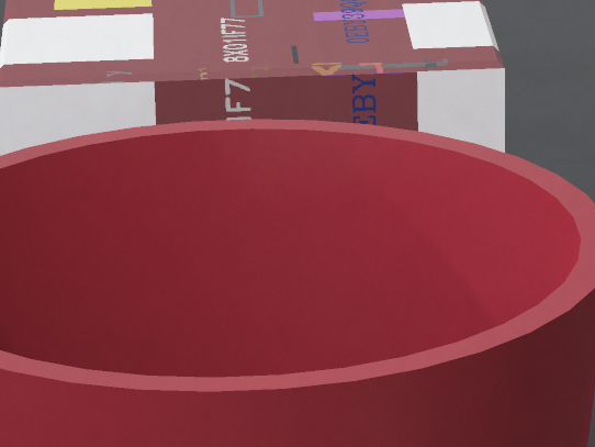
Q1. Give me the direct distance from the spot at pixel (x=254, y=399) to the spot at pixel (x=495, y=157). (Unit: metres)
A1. 0.061

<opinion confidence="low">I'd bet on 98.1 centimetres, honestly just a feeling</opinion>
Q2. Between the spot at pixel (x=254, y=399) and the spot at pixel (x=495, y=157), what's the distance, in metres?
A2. 0.061

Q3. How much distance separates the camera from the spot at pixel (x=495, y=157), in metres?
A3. 0.345

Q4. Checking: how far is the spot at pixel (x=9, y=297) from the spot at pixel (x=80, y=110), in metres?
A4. 0.094

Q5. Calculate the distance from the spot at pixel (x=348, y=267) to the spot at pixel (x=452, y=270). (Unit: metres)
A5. 0.012

